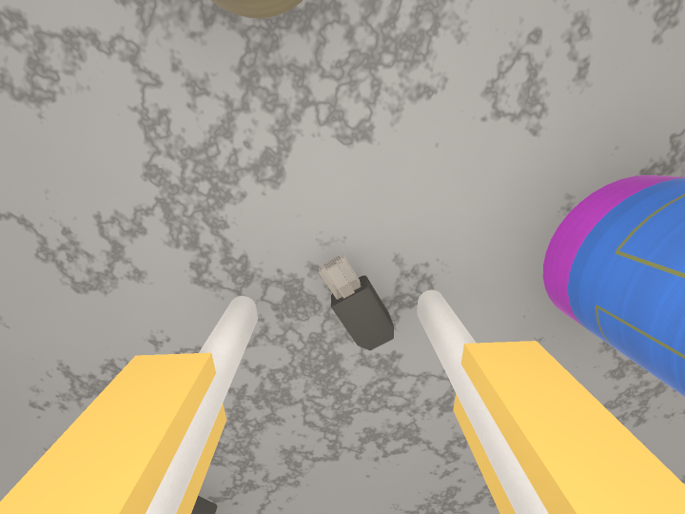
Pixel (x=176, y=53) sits 3.9 inches from the camera.
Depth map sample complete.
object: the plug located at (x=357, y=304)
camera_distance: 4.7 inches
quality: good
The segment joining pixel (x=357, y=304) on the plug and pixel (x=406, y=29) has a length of 4 inches.
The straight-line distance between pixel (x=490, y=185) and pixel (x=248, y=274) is 4.3 inches.
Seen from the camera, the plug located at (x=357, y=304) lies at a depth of 4.7 inches.
